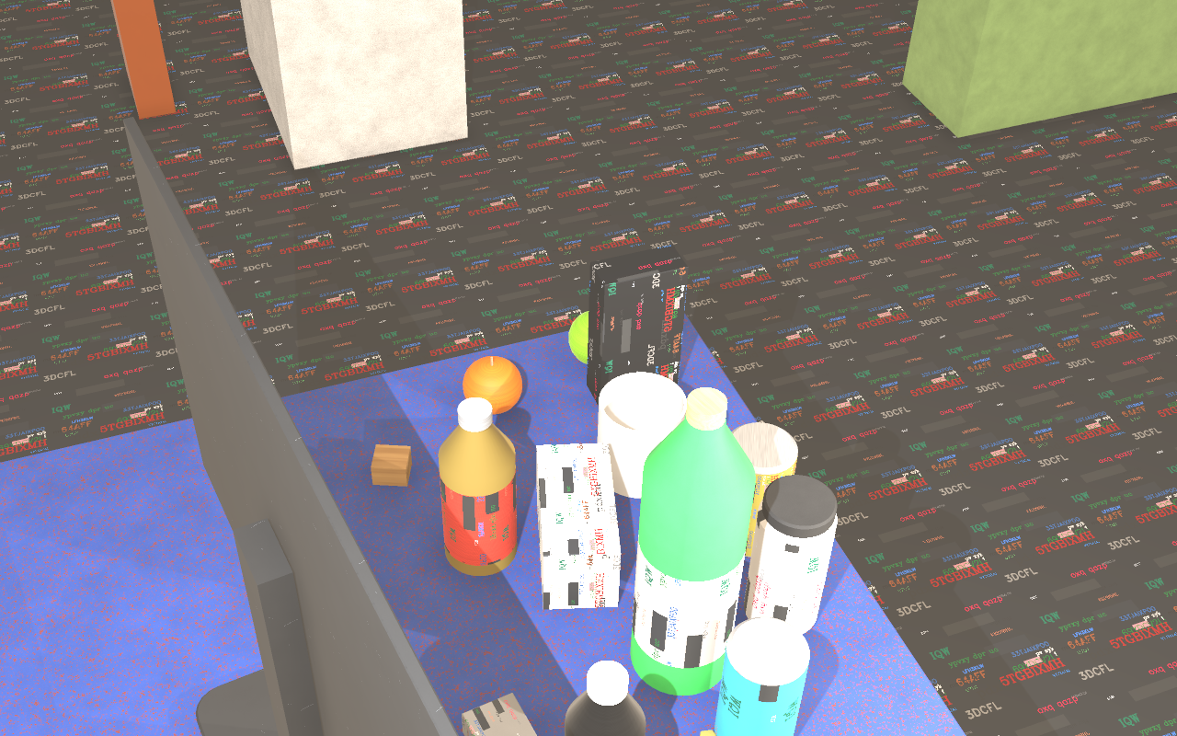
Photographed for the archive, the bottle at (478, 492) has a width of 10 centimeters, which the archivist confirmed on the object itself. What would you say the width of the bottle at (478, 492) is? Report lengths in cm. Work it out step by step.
Real size = 10.0 cm (given)
There's nothing to calculate: the width is 10.0 cm.
